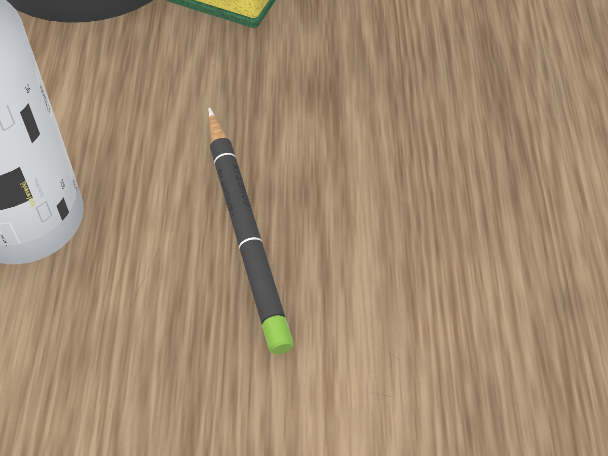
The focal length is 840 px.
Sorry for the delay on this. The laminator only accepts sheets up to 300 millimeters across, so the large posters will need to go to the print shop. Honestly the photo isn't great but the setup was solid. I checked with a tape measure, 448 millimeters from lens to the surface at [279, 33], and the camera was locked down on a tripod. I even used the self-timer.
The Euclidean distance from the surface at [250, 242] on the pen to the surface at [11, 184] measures 100 millimeters.
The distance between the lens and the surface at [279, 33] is 448 millimeters.
